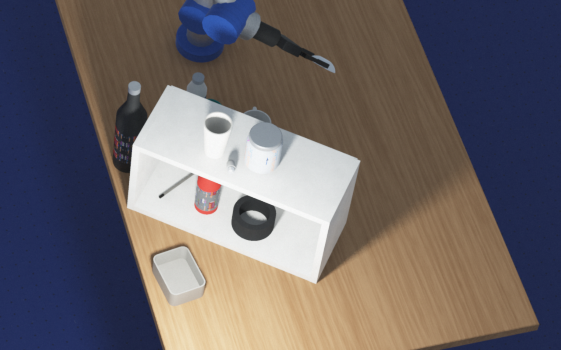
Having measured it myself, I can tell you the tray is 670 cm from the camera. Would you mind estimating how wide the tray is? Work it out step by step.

Depth = 670.0 cm (from the question)
Edges: (159, 285), (197, 266)
Size in the image = sqrt((197 - 159)**2 + (285 - 266)**2) = 42 px
Focal length ~ 2230 px
Actual size = depth * size in the image / focal length = 670.0 * 42 / 2230 = 12.6 cm
